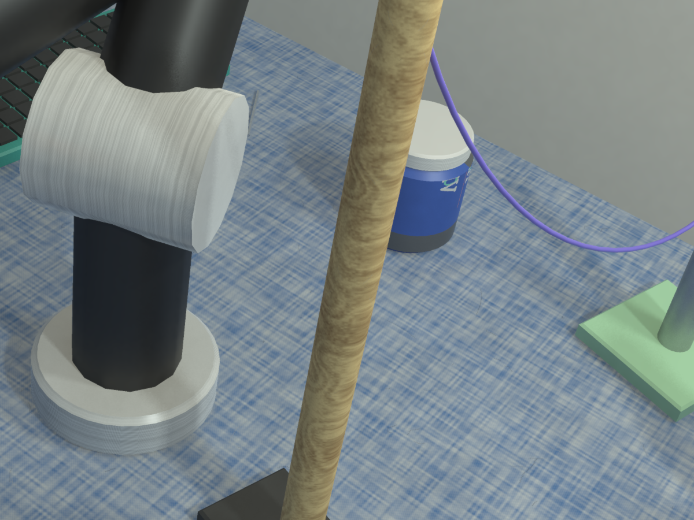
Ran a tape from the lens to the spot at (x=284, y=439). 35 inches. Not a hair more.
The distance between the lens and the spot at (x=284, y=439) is 35 inches.
